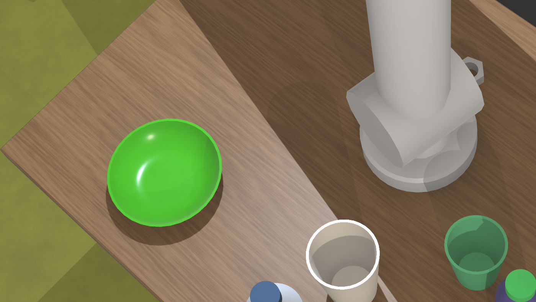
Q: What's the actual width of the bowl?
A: I'd put it at 0.14 m.
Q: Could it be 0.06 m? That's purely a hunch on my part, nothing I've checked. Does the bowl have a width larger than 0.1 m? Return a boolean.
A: true
